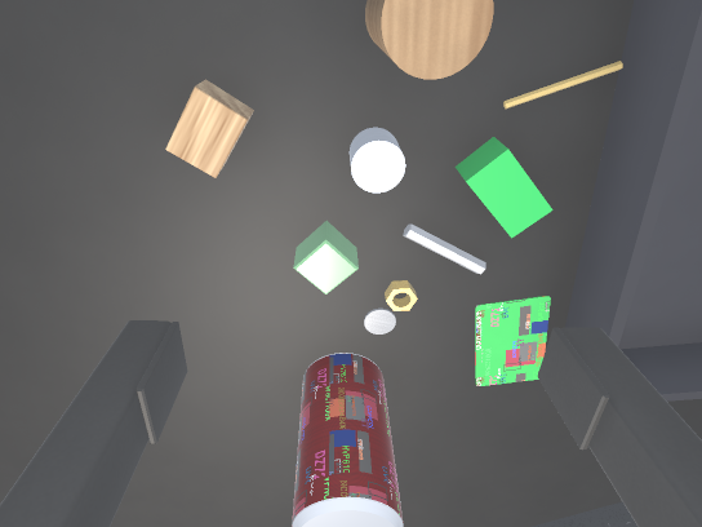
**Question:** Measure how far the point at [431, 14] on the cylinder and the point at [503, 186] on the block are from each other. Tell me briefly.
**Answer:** About 122 mm, straight-line.

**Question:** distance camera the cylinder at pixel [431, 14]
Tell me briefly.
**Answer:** Maybe 147 mm.

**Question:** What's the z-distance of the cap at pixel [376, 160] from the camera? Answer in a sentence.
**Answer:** It's about 232 mm away.

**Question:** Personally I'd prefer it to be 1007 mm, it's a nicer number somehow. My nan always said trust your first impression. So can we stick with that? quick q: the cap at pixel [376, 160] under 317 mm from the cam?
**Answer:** yep

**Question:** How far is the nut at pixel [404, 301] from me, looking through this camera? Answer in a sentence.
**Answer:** I'd say 311 mm.

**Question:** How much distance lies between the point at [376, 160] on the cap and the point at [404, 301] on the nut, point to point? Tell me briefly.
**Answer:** Close to 117 mm.

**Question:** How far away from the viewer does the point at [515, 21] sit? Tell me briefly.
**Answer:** Looks like 224 mm.

